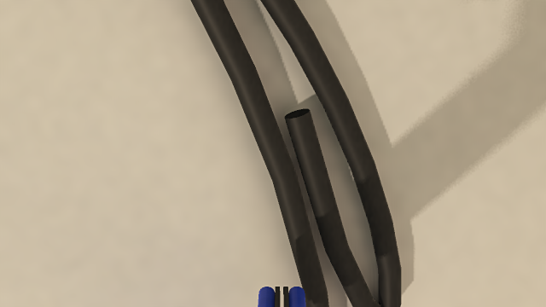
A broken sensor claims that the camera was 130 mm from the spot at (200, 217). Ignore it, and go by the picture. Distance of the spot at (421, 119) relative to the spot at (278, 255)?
Approximately 56 mm
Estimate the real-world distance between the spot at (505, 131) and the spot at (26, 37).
Approximately 134 mm
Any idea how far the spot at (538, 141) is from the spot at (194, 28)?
Approximately 114 mm
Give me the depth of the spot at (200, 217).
Approximately 122 mm
